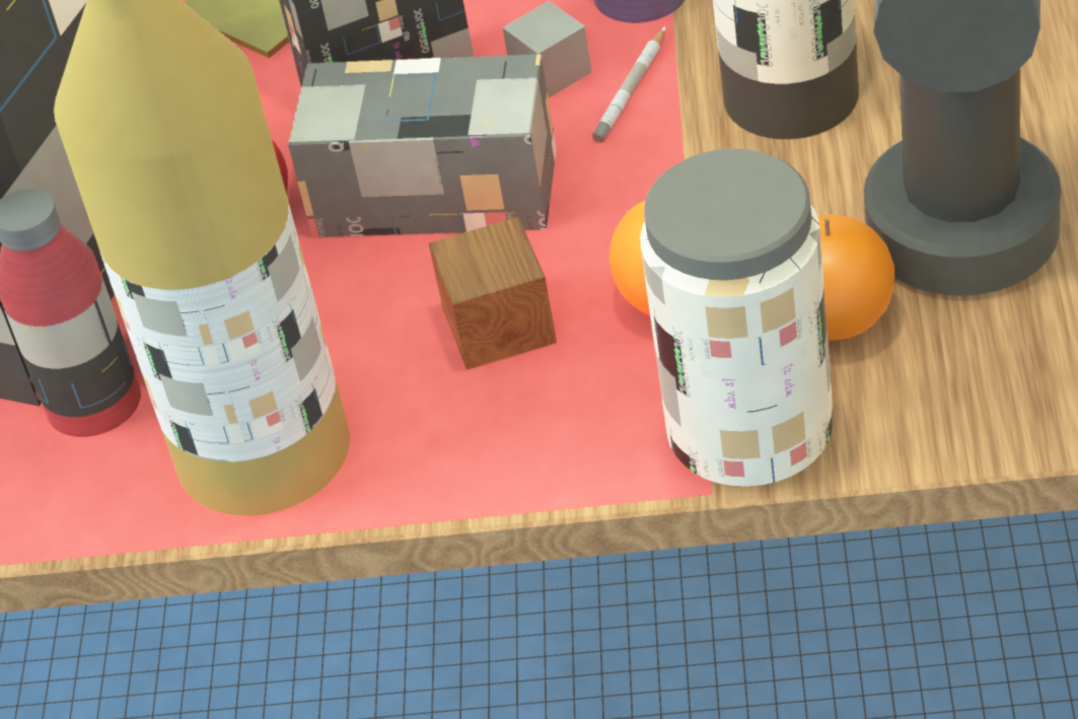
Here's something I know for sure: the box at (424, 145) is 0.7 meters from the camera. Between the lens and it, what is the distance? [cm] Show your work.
Depth = 70.0 cm (from the question)
There's nothing to calculate: the depth is 70.0 cm.
